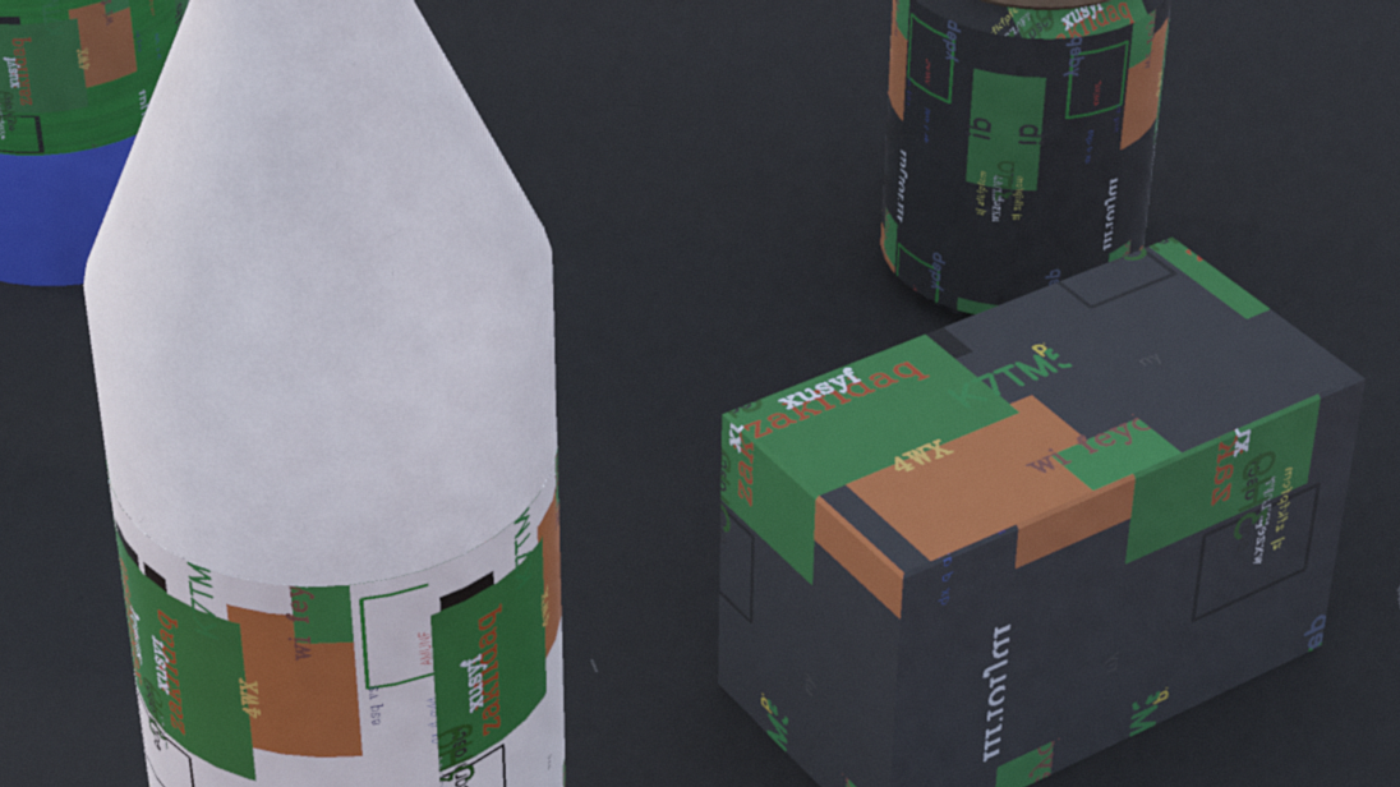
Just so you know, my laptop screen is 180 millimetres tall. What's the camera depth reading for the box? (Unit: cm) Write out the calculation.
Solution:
True size ≈ 15.3 cm
Opposite edges: (718, 674), (1355, 372)
Size in the image = √((1355 - 718)² + (674 - 372)²) = 705 px
Focal length ≈ 3290 px
Depth = focal length × true size / size in the image = 3290 × 15.3 / 705 = 71.4 cm
